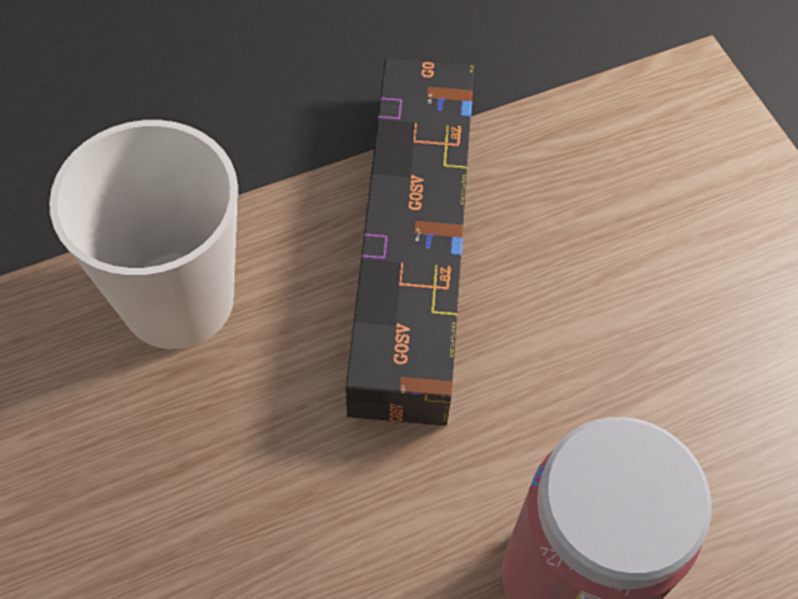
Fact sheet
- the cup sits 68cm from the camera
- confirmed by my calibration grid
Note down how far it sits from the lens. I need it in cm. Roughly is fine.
68
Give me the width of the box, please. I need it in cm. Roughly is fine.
6
